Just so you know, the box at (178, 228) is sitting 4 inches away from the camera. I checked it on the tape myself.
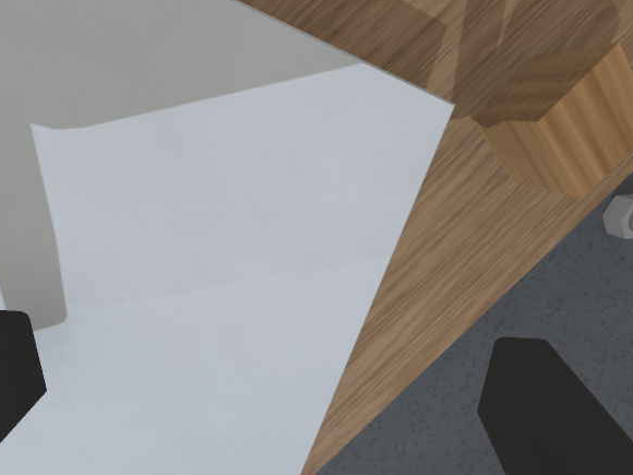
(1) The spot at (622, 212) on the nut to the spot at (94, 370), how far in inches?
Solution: 7.5 inches
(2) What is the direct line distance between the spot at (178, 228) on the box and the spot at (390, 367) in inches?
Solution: 4 inches
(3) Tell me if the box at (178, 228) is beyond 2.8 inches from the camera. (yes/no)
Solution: yes
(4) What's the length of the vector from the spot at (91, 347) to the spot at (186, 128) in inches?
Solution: 2.4 inches
